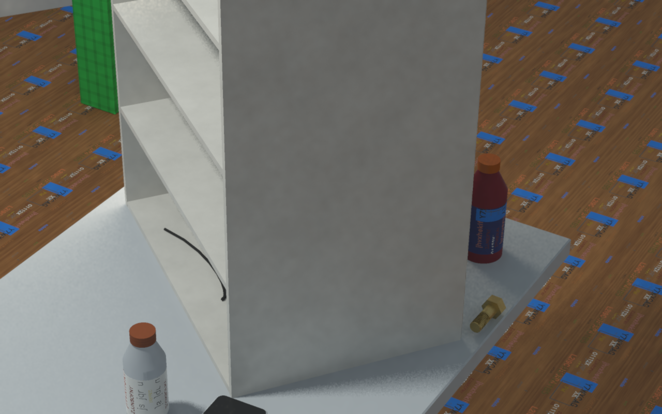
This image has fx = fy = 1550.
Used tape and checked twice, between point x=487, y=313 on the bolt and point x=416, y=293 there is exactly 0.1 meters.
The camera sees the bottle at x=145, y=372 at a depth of 1.31 meters.
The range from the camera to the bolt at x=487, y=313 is 1.48 meters.
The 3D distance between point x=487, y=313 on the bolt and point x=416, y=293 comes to 0.1 meters.
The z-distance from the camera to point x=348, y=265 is 1.36 meters.
